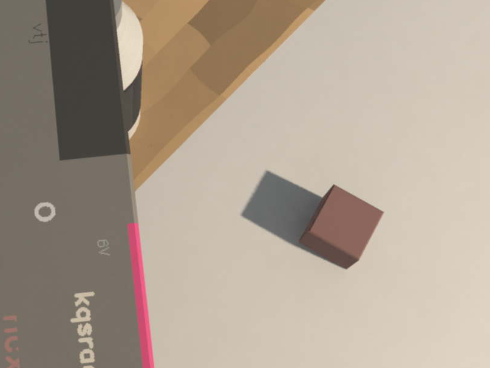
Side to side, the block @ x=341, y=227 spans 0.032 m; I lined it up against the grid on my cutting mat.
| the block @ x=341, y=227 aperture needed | 0.032 m |
